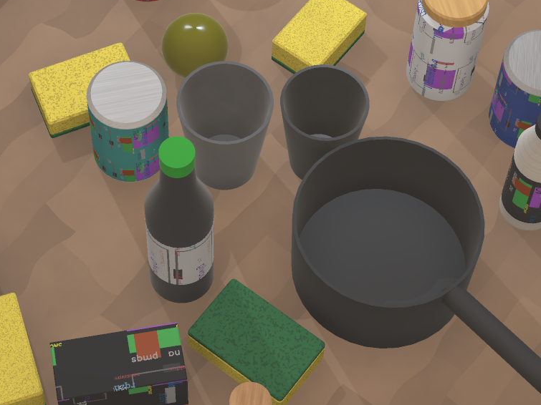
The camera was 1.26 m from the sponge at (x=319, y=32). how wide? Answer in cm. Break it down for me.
Depth ≈ 126.0 cm, as given
Edge pixels: (296, 15), (342, 57)
Size in pixels = √((342 - 296)² + (57 - 15)²) = 62 px
Focal length ≈ 1690 px
Actual size = depth · size in pixels / focal length = 126.0 · 62 / 1690 = 4.6 cm
